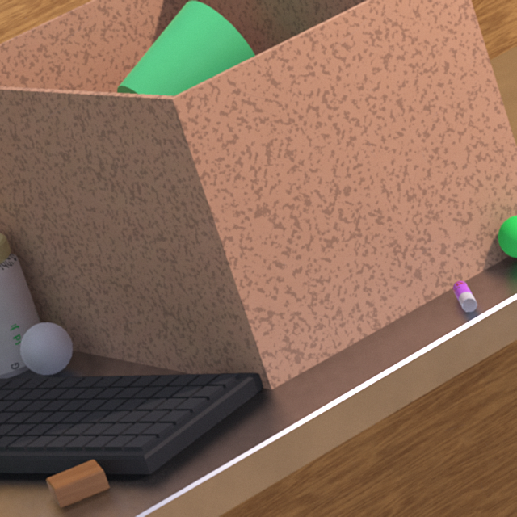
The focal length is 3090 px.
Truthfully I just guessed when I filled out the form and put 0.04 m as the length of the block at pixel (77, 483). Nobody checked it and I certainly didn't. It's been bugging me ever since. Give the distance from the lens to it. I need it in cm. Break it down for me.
True size ≈ 3.7 cm
Edges: (52, 494), (103, 473)
Size in the image = √((103 − 52)² + (494 − 473)²) = 55 px
Depth = focal length × true size ÷ size in the image = 3090 × 3.7 ÷ 55 = 207.9 cm
